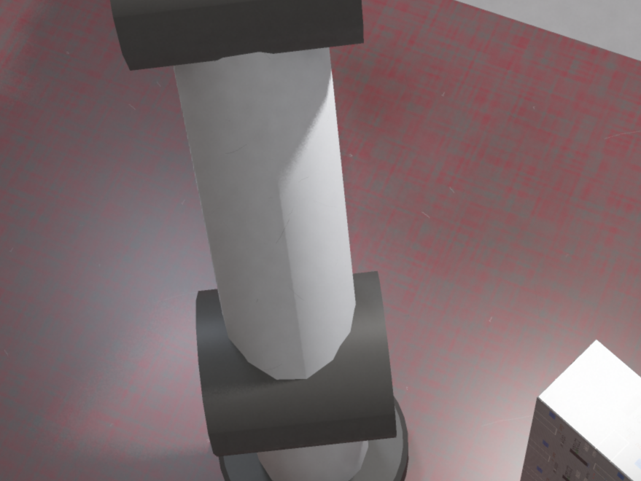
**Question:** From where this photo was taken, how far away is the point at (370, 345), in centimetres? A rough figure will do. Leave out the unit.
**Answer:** 94

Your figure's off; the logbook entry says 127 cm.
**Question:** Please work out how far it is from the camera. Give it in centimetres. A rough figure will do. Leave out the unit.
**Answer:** 127

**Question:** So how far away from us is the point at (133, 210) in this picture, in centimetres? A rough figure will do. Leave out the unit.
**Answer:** 172

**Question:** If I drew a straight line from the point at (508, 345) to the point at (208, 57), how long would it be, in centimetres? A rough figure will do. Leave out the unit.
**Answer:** 70

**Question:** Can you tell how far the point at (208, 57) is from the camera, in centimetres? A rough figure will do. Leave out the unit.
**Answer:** 102

